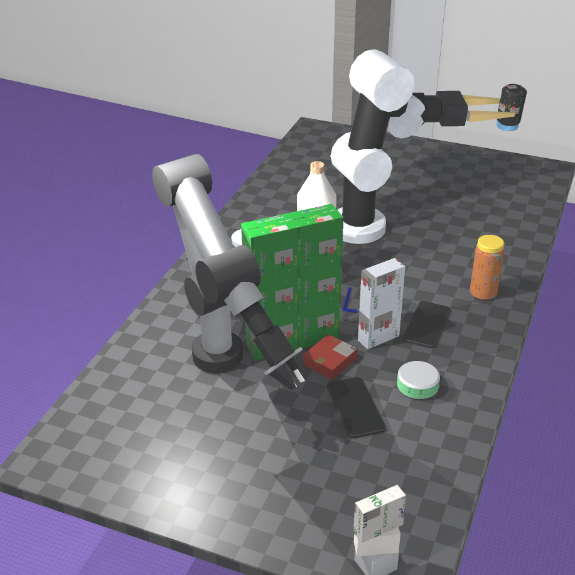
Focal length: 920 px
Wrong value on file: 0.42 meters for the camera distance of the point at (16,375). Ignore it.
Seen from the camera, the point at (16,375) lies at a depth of 3.2 meters.
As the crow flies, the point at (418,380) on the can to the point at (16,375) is 1.83 meters.
